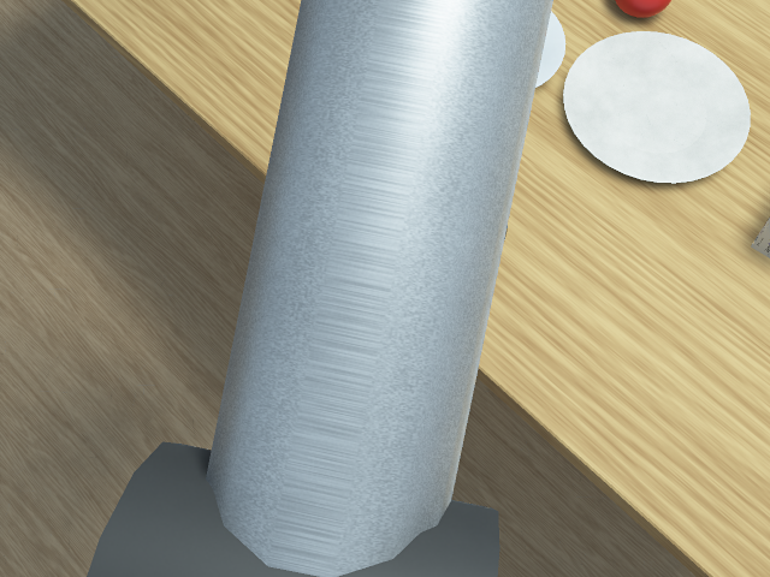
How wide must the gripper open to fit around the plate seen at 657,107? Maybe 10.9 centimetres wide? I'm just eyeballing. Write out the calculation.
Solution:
Distance from the camera ≈ 93.8 cm
Endpoints: (566, 77), (746, 136)
Span in the image = √((746 − 566)² + (136 − 77)²) = 189 px
Focal length ≈ 820 px
True span = distance from the camera × span in the image / focal length = 93.8 × 189 / 820 = 21.6 cm
